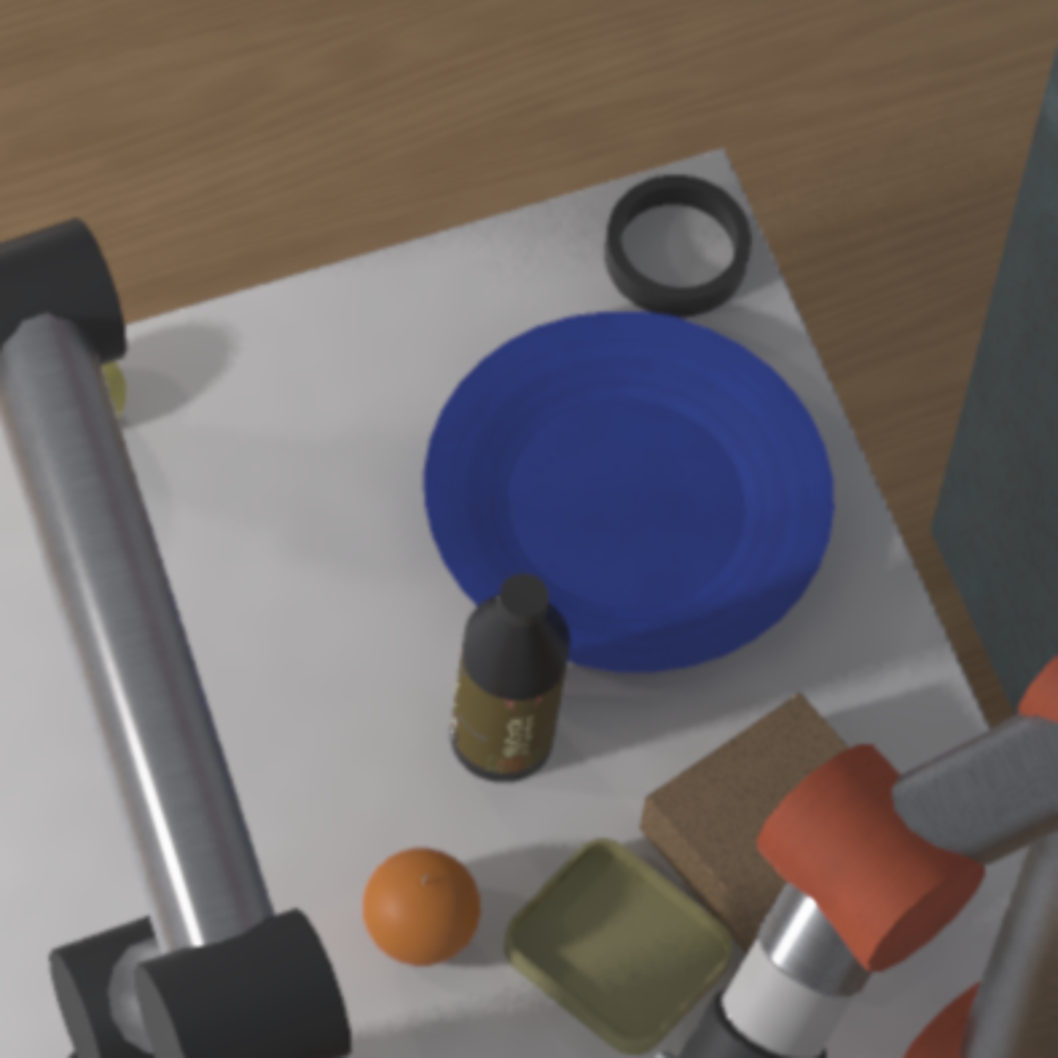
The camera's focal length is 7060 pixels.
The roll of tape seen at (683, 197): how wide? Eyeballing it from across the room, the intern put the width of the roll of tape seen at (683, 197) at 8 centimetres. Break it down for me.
Distance from the camera ≈ 458.3 cm
Endpoints: (605, 245), (750, 245)
Size in pixels = 750 - 605 = 145 px
Real size = distance from the camera * size in pixels / focal length = 458.3 * 145 / 7060 = 9.4 cm
